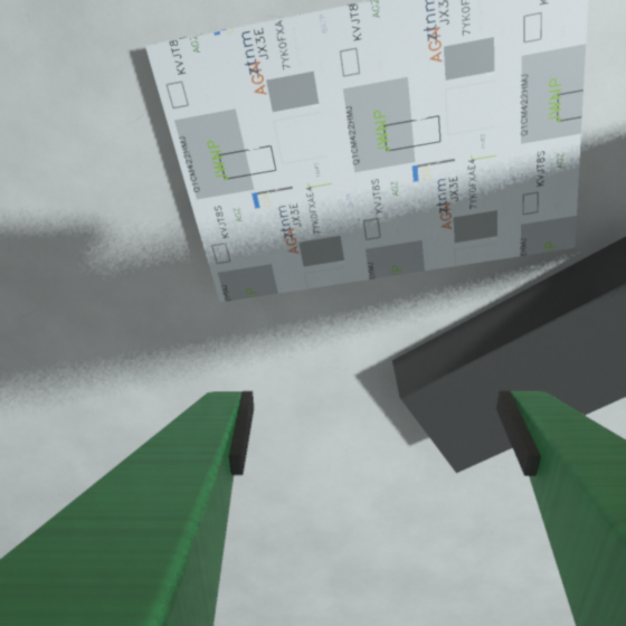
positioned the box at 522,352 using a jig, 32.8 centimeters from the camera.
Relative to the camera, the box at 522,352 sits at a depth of 32.8 centimeters.
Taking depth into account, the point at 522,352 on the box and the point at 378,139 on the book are 14.8 centimeters apart.
